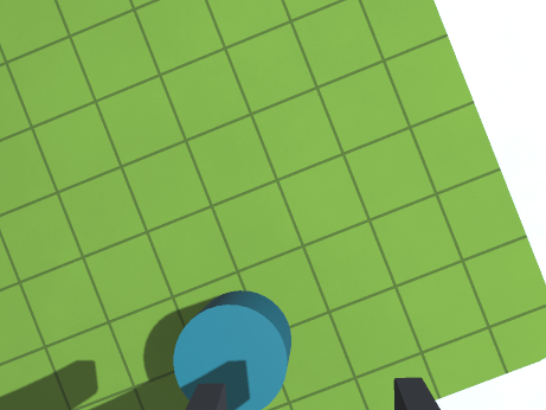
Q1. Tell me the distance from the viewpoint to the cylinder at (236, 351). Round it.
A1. 0.22 meters

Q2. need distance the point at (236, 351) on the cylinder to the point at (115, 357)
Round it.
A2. 0.06 meters

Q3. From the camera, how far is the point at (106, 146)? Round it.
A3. 0.26 meters

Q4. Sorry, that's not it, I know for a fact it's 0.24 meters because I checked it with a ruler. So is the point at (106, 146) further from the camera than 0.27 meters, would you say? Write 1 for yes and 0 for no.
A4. 0

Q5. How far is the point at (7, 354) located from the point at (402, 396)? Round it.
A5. 0.18 meters

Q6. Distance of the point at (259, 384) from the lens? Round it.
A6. 0.21 meters

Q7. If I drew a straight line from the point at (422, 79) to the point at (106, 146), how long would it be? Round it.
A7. 0.12 meters

